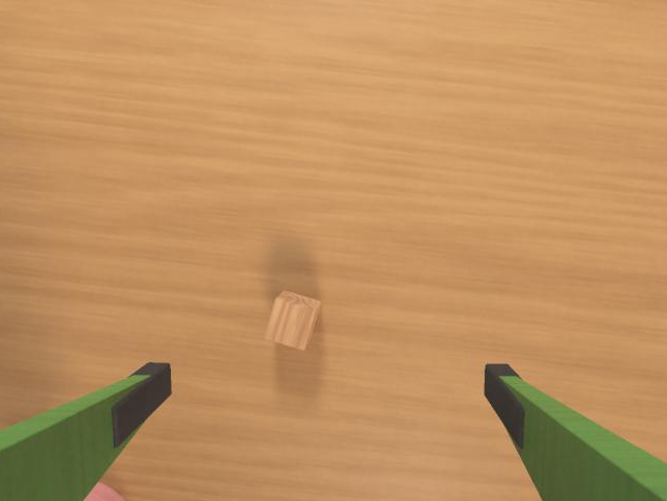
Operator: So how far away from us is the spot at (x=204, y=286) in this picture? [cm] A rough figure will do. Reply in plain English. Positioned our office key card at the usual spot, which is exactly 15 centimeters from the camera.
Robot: Its depth is about 27 centimeters.
